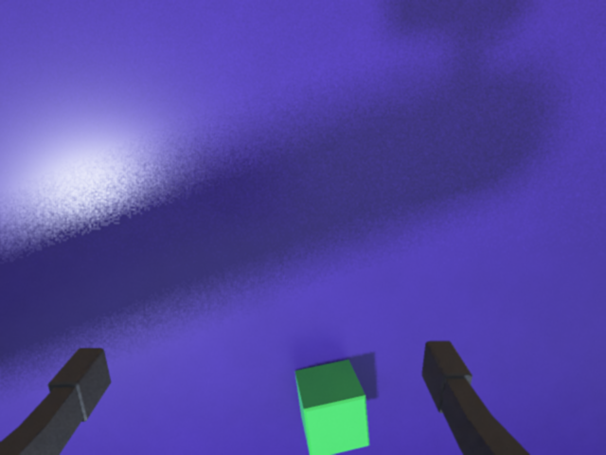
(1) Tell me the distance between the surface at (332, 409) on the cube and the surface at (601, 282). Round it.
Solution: 26 centimetres
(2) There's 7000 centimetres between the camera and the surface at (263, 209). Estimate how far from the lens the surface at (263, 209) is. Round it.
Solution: That 7000 centimetres doesn't fit this picture. I'd estimate 26 centimetres.
